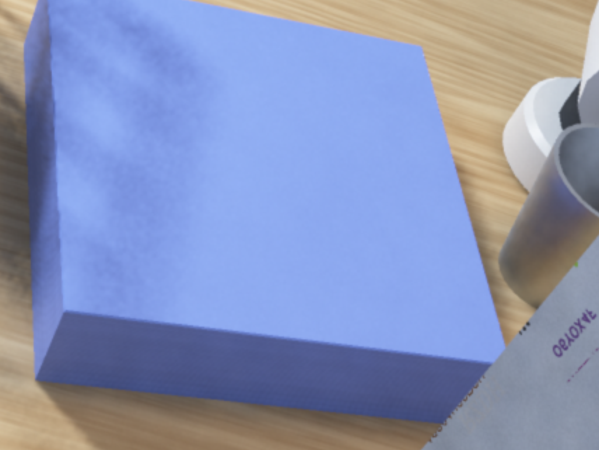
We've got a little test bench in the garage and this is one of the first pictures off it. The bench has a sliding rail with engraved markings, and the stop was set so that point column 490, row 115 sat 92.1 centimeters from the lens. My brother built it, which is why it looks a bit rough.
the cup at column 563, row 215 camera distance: 76.7 centimeters
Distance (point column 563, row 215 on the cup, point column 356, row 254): 12.6 centimeters
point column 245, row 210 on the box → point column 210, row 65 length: 10.2 centimeters
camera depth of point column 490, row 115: 92.1 centimeters
